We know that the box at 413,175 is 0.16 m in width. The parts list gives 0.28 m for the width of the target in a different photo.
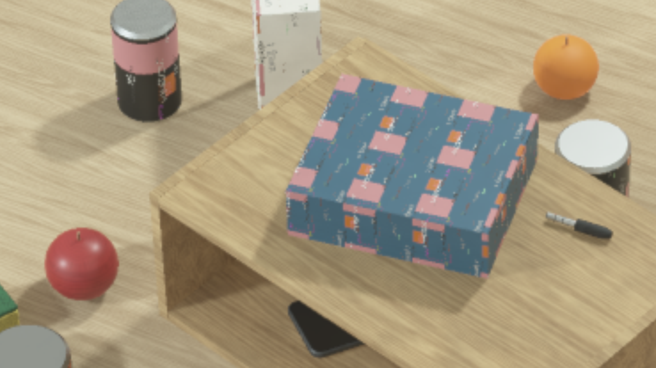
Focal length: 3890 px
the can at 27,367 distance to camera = 2.92 m.
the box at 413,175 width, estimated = 0.16 m.
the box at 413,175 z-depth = 2.83 m.
